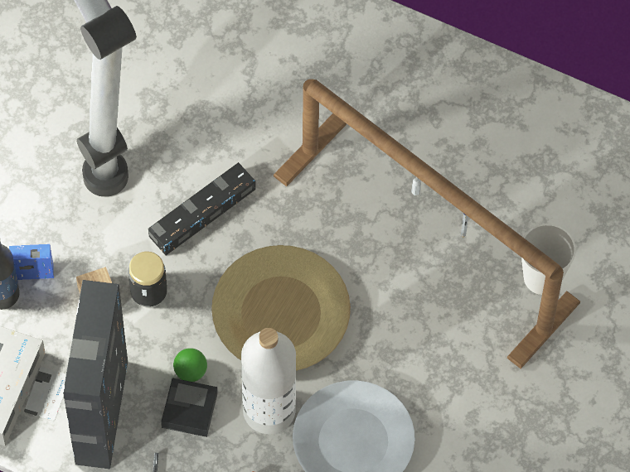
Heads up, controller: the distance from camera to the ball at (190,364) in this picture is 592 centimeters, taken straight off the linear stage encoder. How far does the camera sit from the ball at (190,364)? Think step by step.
Distance from the camera = 592.0 cm, as given
Answer: 592.0 cm
